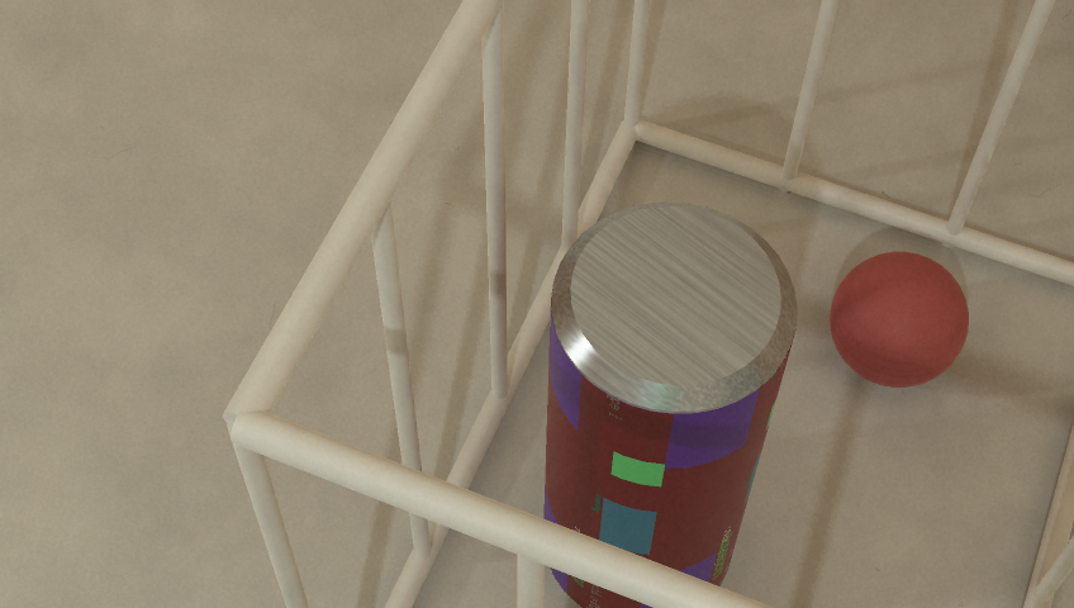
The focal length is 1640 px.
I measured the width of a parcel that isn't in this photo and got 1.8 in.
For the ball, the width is 1.5 in.
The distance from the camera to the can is 13.4 in.
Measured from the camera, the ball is 18.2 in away.
